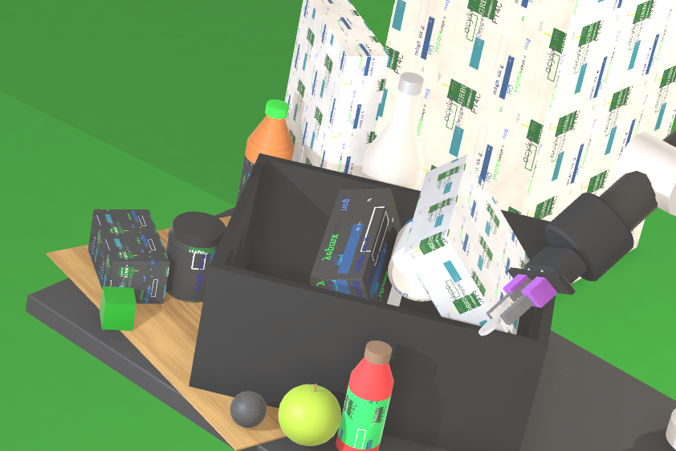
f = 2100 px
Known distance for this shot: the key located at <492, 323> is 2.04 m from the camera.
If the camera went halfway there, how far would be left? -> 1.02 m
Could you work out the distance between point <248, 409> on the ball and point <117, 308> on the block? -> 0.24 m
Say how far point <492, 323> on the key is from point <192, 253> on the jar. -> 0.68 m
